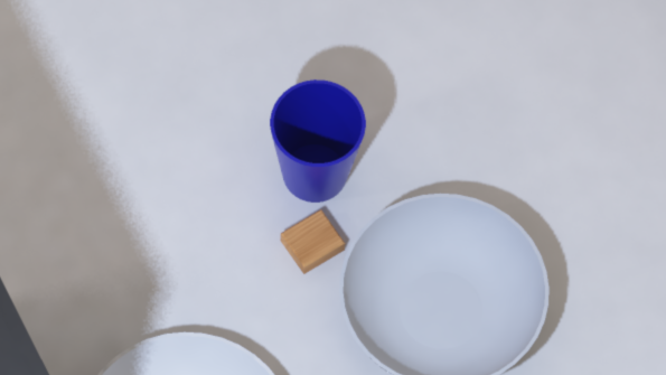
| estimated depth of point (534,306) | 3 m |
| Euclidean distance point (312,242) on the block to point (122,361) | 0.2 m |
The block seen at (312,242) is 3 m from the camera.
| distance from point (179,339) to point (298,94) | 0.2 m |
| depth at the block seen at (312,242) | 3 m |
